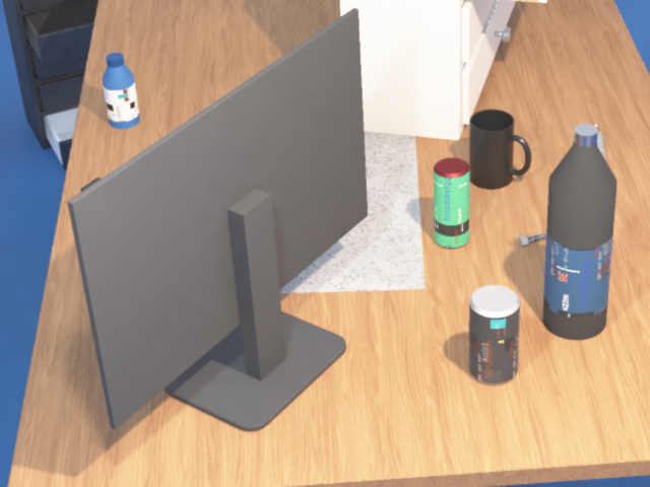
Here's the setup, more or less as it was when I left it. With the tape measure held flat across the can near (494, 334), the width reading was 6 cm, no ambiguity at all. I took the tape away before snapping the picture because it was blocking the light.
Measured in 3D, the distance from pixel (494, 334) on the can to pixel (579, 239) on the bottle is 16 cm.
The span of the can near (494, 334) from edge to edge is 6 cm.
